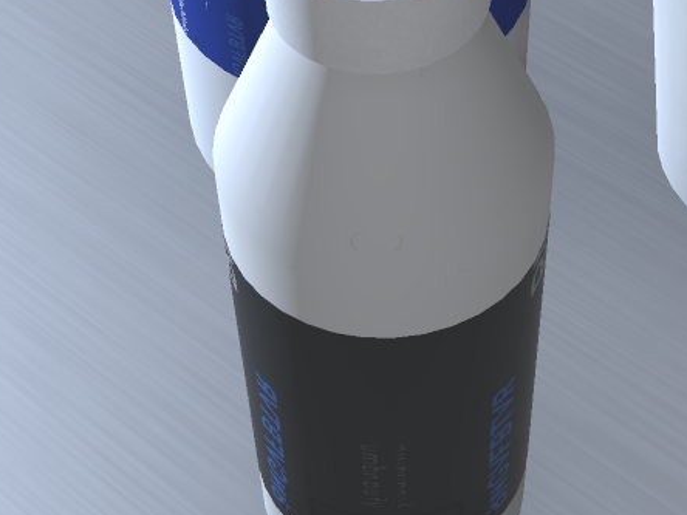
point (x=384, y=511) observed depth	292 mm
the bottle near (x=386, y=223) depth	236 mm
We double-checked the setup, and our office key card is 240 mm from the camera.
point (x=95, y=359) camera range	354 mm
